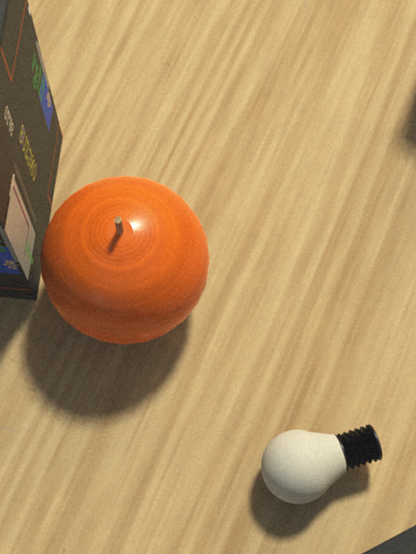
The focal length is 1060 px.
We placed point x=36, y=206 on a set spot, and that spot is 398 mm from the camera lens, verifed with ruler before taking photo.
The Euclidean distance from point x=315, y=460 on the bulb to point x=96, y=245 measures 108 mm.
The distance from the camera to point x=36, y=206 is 398 mm.
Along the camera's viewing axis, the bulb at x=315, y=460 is 374 mm out.
